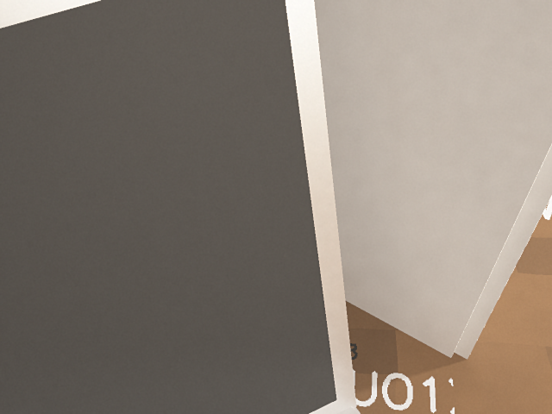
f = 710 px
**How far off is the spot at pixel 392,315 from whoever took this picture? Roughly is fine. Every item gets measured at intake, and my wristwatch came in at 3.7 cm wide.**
33 cm

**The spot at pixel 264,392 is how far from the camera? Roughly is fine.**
27 cm

